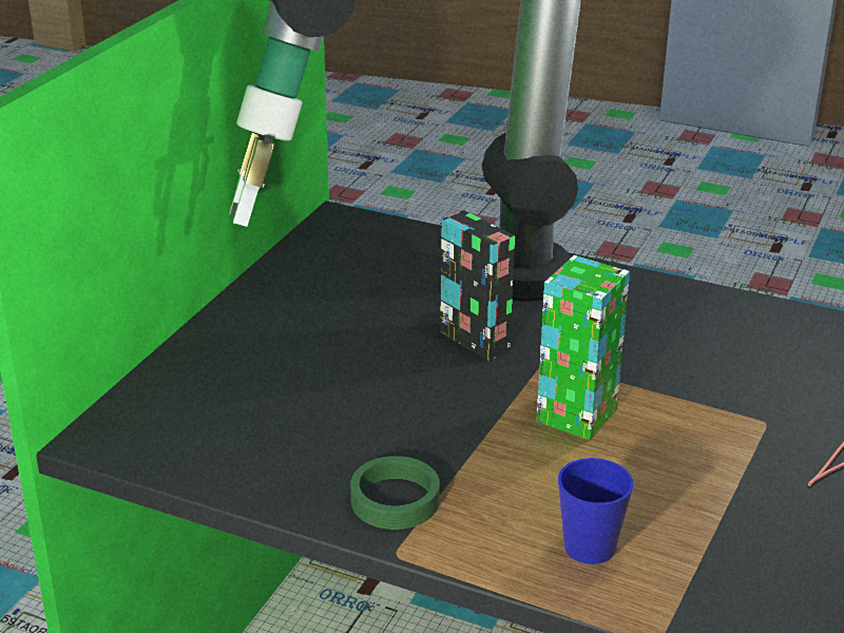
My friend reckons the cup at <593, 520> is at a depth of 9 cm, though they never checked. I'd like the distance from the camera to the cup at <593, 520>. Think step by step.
Real size ≈ 6.3 cm
Endpoints: (561, 511), (626, 511)
Size in pixels = 626 − 561 = 65 px
Focal length ≈ 1390 px
Distance = focal length × real size / size in pixels = 1390 × 6.3 / 65 = 134.7 cm
